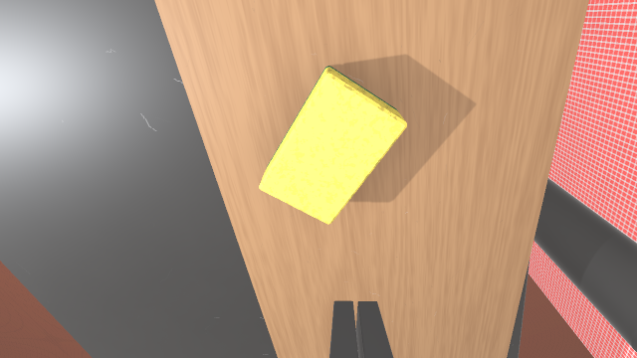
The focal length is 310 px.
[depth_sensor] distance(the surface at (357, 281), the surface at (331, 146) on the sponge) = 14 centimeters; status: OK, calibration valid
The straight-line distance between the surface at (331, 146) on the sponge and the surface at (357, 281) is 14 centimeters.
